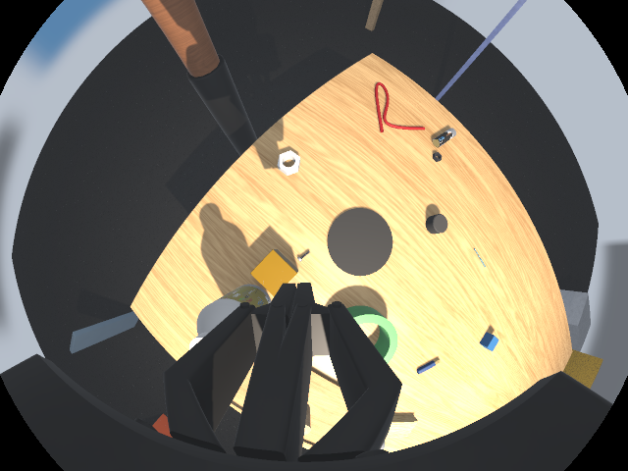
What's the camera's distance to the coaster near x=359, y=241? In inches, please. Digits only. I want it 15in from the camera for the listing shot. 12.5
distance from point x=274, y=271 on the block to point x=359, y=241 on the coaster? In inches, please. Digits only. 5.3
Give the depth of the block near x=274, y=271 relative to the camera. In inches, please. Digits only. 10.7
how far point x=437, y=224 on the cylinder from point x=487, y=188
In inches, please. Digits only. 7.5
